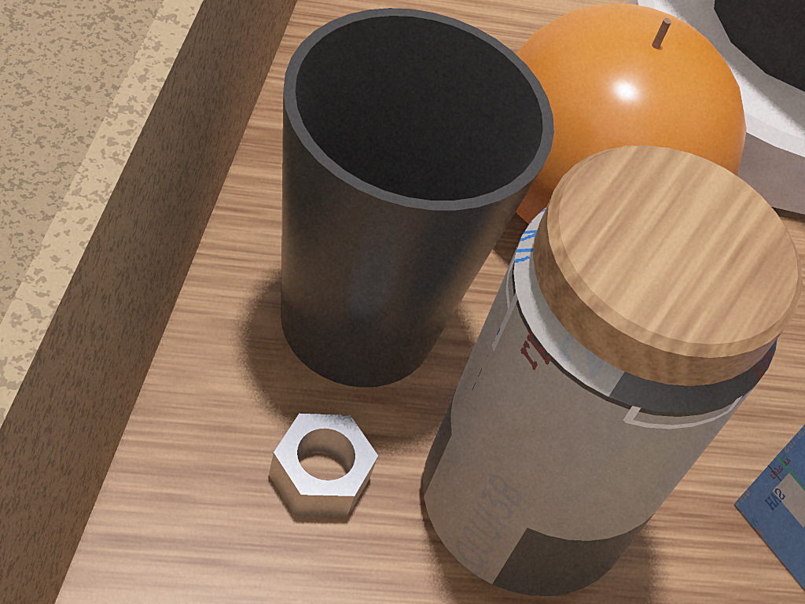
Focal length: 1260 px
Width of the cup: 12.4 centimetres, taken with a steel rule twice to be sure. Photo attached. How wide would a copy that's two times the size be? 24.8 centimetres
